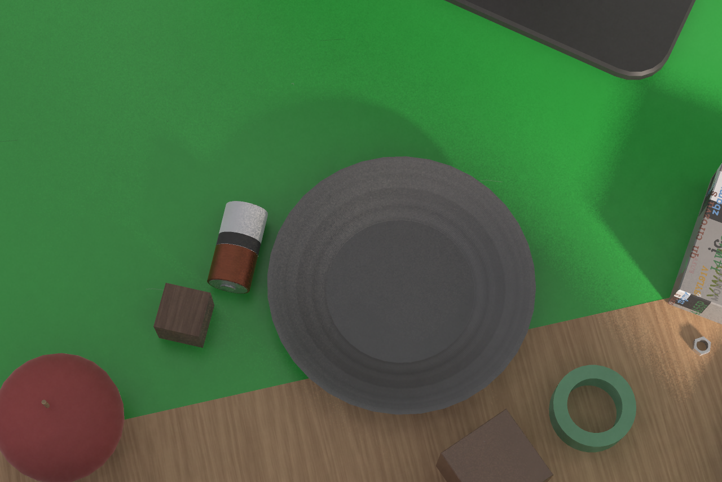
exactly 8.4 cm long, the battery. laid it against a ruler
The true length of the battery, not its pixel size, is 8.4 cm.
